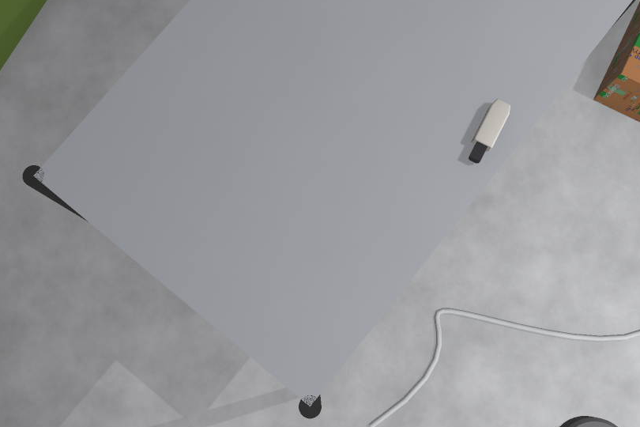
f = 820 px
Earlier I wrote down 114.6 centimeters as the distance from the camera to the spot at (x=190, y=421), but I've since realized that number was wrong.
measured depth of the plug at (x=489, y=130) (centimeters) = 55
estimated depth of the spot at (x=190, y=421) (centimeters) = 93.5
